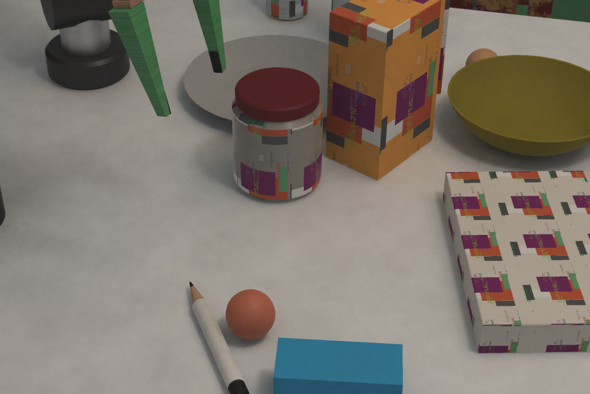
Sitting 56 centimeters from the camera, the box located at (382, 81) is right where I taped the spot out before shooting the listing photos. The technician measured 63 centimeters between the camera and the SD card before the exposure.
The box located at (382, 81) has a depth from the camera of 56 centimeters.
